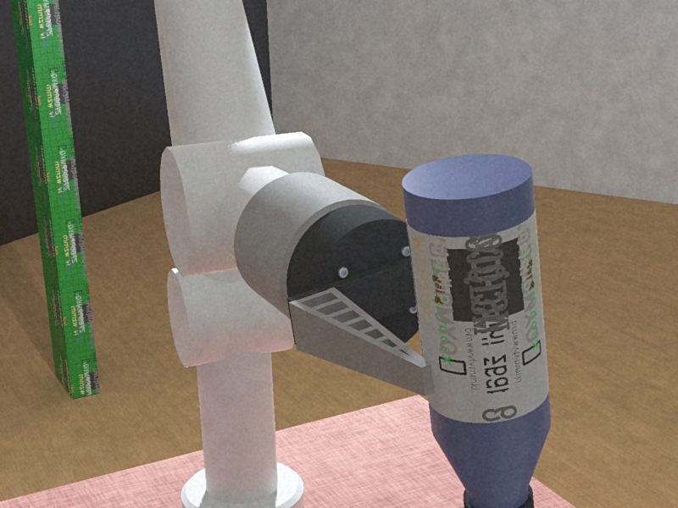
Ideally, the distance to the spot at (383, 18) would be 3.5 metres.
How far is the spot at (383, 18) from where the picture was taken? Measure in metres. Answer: approx. 4.62 metres
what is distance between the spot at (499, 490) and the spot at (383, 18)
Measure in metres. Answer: approx. 4.26 metres
